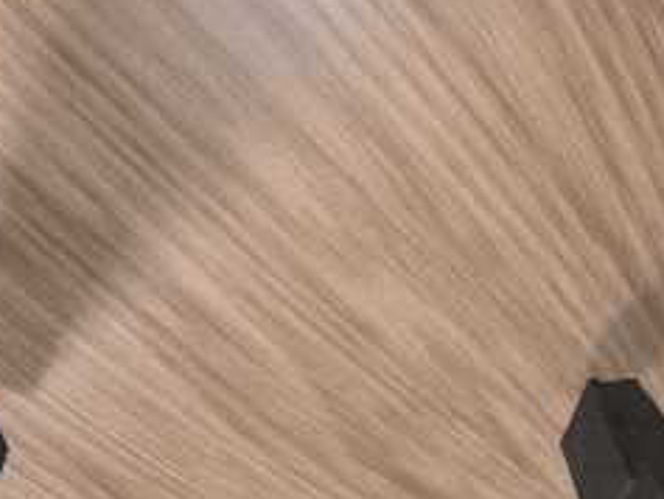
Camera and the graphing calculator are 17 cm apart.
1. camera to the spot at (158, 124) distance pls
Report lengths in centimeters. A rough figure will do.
Measured from the camera, the spot at (158, 124) is 7 cm away.
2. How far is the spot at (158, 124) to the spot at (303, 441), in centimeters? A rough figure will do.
The 3D distance between the spot at (158, 124) and the spot at (303, 441) comes to 6 cm.
